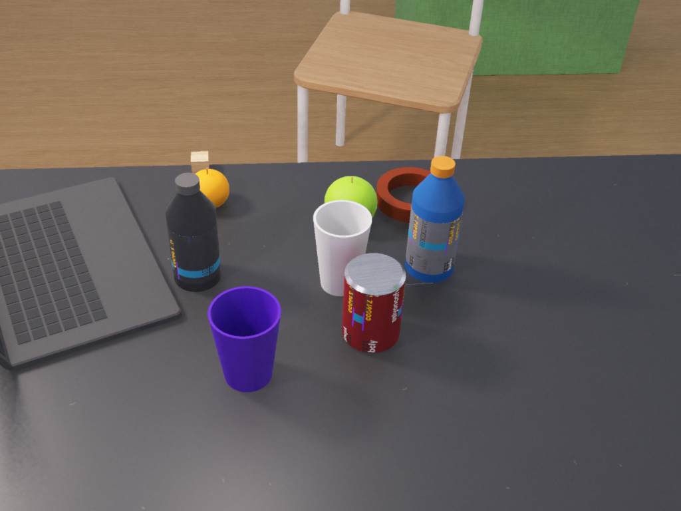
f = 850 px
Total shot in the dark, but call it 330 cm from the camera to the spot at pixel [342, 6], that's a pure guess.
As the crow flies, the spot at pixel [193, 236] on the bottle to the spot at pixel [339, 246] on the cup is 18.6 cm.
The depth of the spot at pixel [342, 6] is 245.9 cm.
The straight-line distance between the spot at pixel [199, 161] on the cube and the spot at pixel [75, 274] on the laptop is 28.2 cm.
